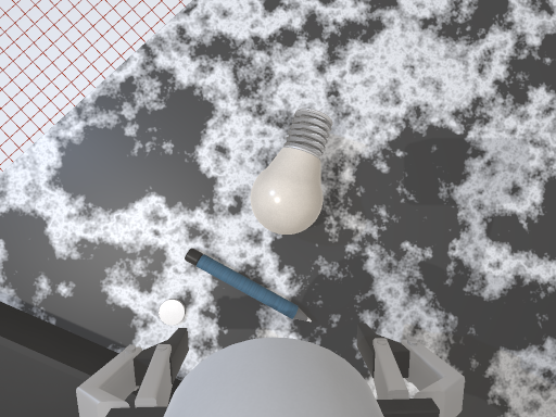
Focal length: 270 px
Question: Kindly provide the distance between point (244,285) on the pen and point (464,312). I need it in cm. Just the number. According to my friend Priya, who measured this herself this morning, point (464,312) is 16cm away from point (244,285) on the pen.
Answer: 16

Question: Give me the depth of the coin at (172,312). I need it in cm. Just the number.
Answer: 18.7

